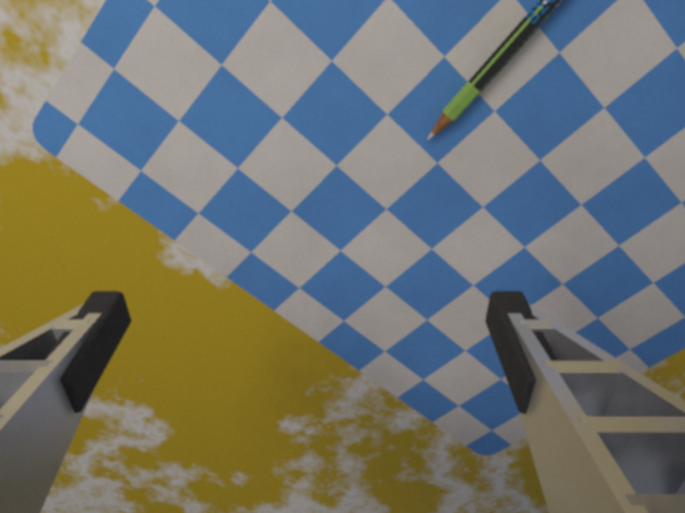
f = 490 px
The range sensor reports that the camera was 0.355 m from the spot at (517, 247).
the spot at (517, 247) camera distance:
0.355 m
